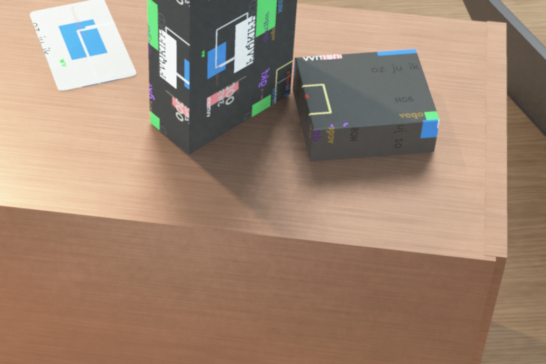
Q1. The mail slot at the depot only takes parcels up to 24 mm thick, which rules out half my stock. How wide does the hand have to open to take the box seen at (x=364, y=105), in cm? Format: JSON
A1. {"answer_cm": 8.6}

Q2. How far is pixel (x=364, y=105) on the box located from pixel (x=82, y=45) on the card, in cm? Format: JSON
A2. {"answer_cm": 20.7}

